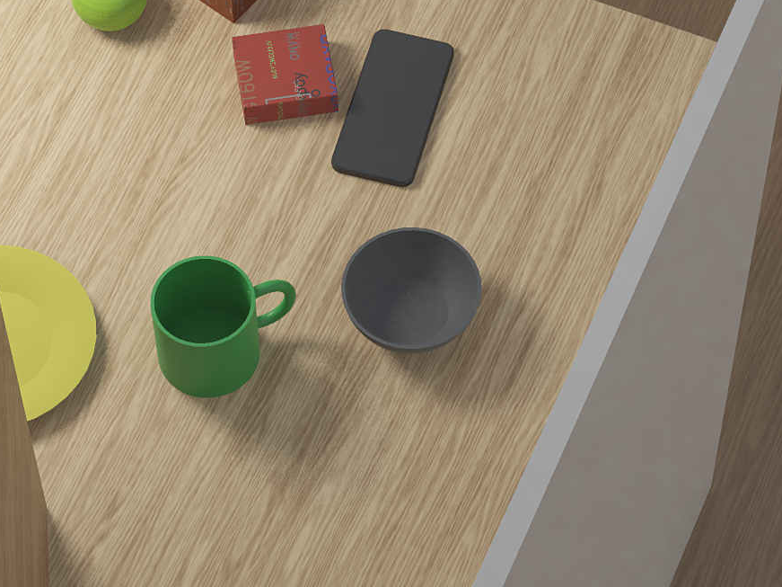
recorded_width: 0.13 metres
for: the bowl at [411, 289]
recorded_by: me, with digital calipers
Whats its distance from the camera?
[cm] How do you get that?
True size = 13.0 cm (as stated)
Edges: (351, 320), (473, 259)
Size in the image = sqrt((473 - 351)**2 + (320 - 259)**2) = 136 px
Focal length ~ 3170 px
Depth = focal length * true size / size in the image = 3170 * 13.0 / 136 = 303.0 cm
